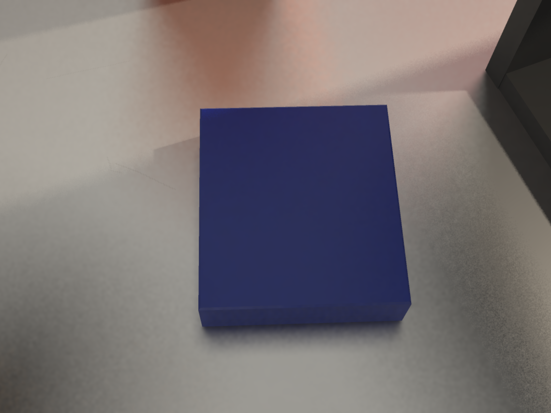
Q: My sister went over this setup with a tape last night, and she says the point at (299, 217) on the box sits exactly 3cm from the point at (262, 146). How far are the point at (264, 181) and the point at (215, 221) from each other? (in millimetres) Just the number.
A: 22
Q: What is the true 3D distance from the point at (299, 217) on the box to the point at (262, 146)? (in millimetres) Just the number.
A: 30
